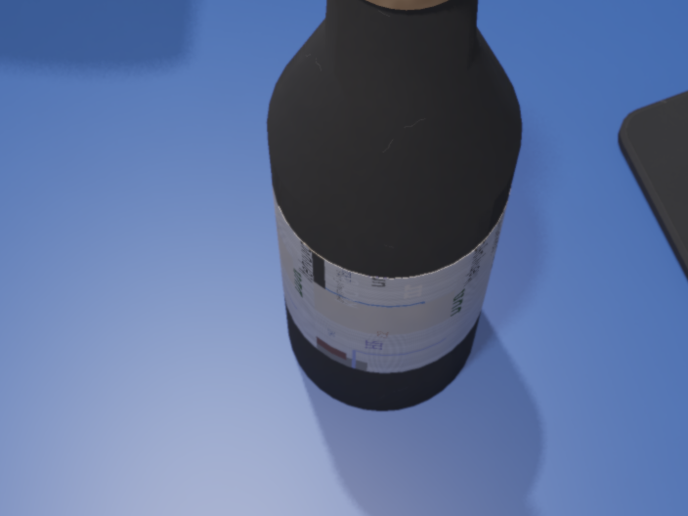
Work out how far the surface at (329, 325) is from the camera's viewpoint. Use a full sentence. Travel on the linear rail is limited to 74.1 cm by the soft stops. Along the camera's viewing axis, the surface at (329, 325) is 41.5 cm out.
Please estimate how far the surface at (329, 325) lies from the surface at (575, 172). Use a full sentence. The distance from the surface at (329, 325) to the surface at (575, 172) is 13.1 cm.
